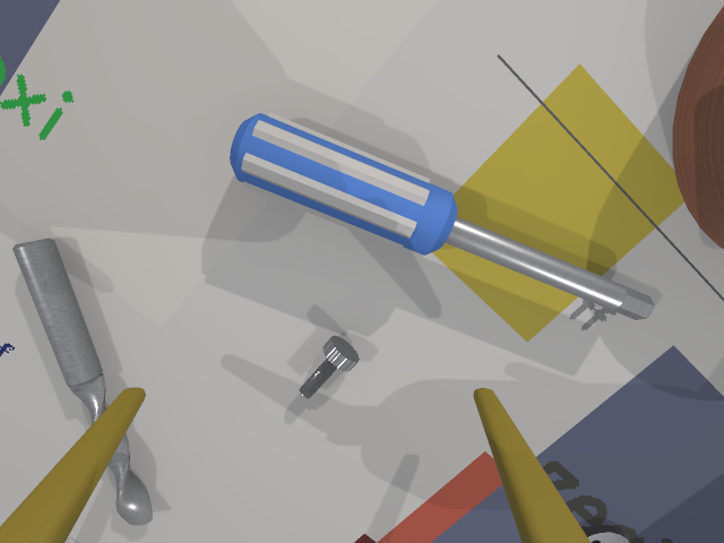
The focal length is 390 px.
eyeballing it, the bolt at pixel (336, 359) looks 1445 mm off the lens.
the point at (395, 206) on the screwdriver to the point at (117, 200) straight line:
89 mm
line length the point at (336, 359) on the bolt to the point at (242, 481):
69 mm
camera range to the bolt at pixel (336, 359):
123 mm
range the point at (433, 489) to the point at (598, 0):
166 mm
